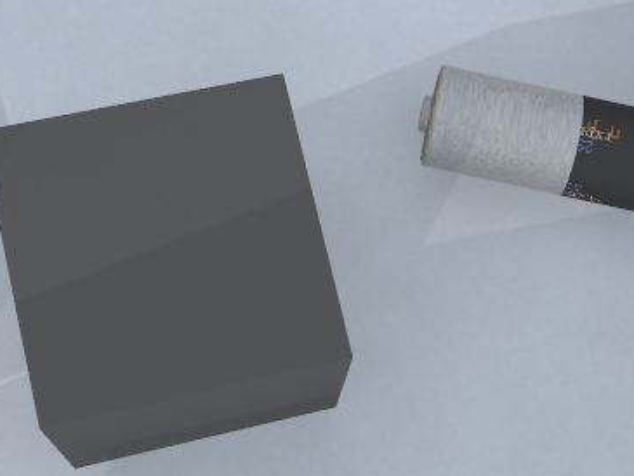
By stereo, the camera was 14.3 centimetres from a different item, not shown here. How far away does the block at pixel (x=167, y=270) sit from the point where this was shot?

17.4 centimetres

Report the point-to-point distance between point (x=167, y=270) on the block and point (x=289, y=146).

2 centimetres

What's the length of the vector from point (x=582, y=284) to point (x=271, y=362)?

5.9 centimetres

